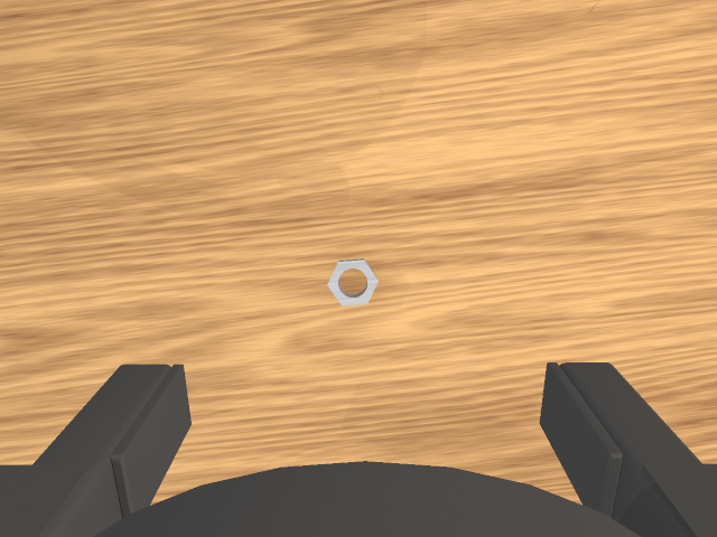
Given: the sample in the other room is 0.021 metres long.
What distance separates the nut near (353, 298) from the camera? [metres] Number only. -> 0.148
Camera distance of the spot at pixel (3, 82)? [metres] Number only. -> 0.149
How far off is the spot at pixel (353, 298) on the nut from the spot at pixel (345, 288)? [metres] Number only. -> 0.008
